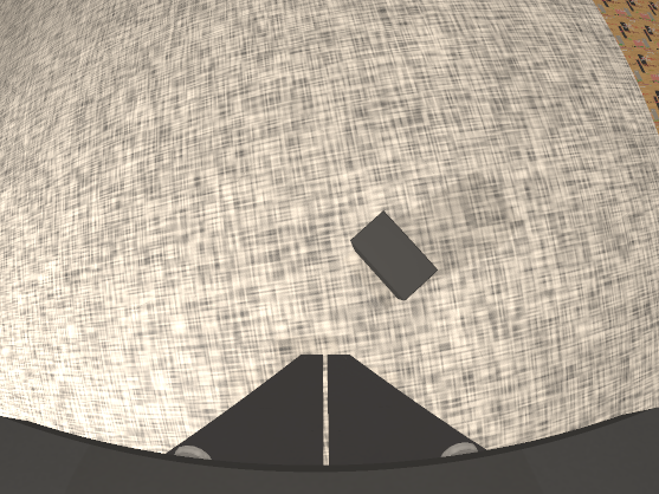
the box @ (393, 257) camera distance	27cm
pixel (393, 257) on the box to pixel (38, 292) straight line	47cm
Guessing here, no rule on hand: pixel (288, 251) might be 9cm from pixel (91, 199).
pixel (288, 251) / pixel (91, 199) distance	27cm
